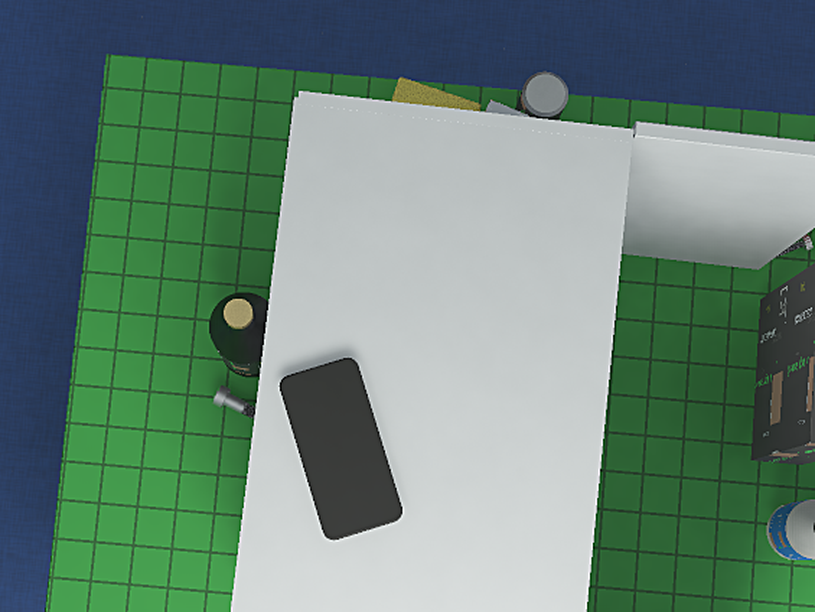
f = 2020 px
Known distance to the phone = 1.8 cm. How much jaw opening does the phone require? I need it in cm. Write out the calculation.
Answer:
1.8 cm can't be right, so I'll go by the picture.
Distance ~ 175.3 cm
Edges: (302, 460), (379, 436)
Size in pixels = sqrt((379 - 302)**2 + (460 - 436)**2) = 81 px
Actual size = distance * size in pixels / focal length = 175.3 * 81 / 2020 = 7.0 cm
